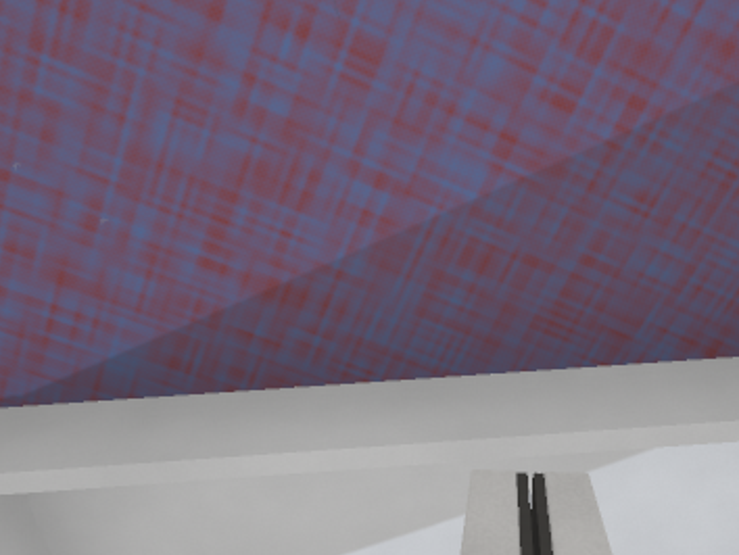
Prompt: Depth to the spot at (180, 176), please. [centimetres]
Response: 16.3 centimetres

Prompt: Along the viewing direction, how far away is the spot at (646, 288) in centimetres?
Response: 15.9 centimetres

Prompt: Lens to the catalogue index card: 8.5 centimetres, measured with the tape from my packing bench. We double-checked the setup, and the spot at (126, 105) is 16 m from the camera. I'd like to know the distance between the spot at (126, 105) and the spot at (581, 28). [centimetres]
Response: 10.9 centimetres

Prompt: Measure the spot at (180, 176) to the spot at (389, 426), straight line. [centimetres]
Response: 8.2 centimetres

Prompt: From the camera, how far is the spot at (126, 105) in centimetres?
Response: I think there's been a mix-up: it looks like 15.7 centimetres, not 16 m.

